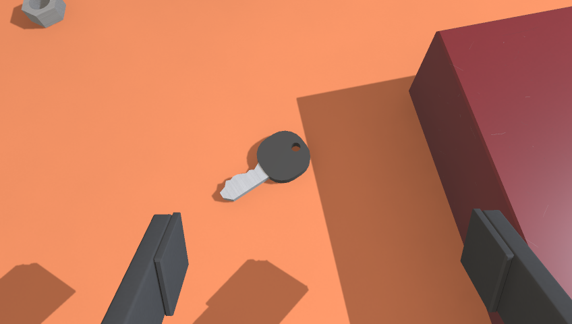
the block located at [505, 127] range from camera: 5.2 inches
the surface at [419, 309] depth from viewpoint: 6 inches
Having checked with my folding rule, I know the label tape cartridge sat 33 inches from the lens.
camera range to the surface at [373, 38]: 7.7 inches
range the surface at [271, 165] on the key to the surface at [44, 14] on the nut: 5.3 inches
